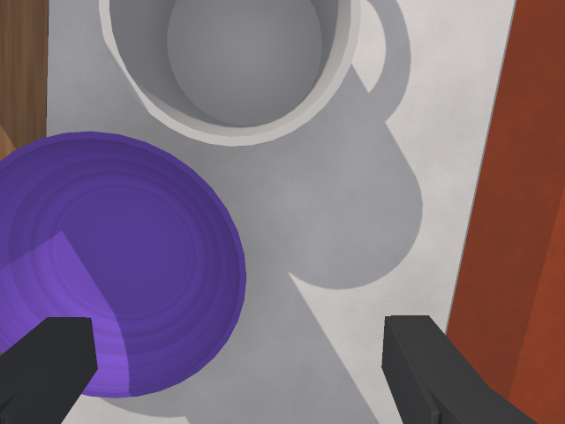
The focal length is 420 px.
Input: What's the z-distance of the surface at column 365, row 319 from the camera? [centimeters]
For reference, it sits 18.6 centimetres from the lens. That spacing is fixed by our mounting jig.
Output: 18.6 centimetres.
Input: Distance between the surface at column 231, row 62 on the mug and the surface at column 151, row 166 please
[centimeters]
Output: About 4.8 centimetres.
